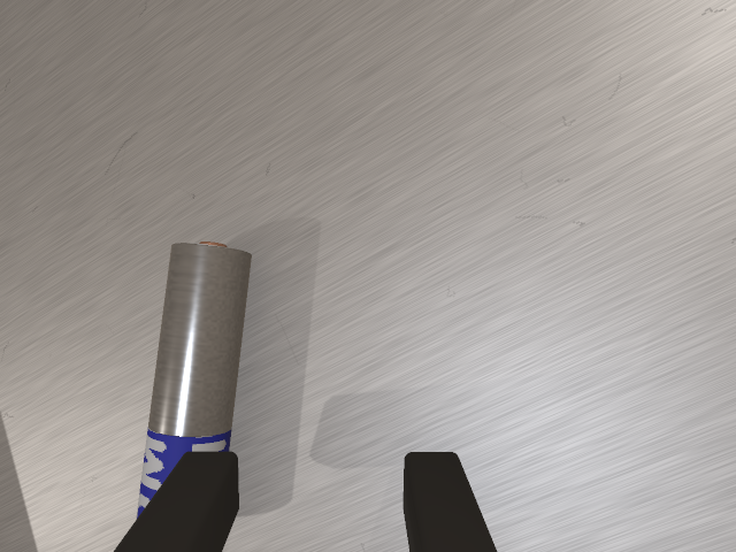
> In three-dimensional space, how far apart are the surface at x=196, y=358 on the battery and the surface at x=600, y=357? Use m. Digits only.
0.08
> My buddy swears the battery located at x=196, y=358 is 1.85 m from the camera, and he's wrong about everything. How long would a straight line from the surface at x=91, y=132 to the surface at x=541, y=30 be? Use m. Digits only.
0.13
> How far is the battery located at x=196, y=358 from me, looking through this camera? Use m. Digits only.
0.1
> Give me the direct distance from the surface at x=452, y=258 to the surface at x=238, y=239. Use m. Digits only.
0.05
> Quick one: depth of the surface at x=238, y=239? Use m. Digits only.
0.12
